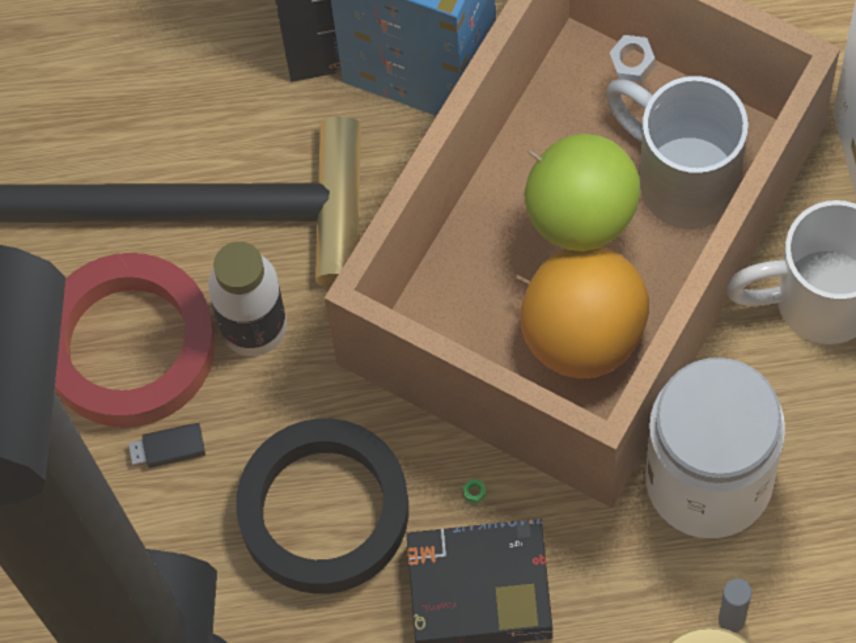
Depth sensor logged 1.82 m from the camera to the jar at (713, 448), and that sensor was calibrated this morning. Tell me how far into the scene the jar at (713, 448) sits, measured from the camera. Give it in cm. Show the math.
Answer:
Depth = 182.0 cm, as given
No estimate is needed, so the answer is 182.0 cm.
